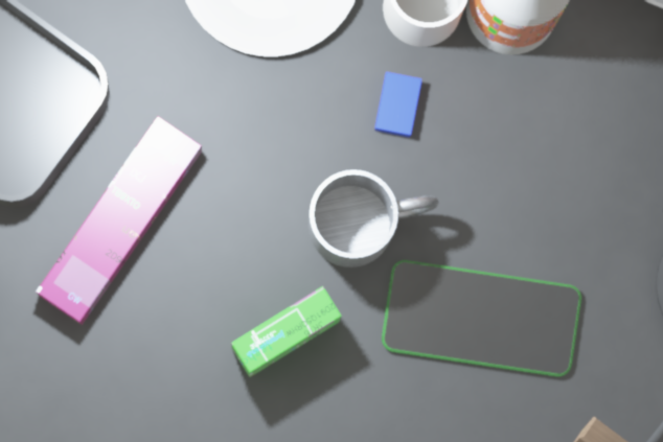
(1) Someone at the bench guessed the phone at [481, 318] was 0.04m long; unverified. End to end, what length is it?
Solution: 0.16m
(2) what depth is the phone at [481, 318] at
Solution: 2.76m
